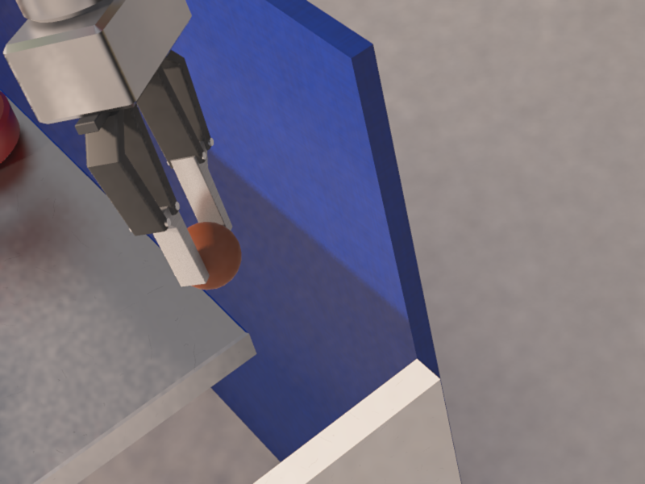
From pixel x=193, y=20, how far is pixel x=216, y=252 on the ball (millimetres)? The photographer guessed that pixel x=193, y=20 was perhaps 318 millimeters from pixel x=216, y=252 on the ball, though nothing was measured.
422 millimeters
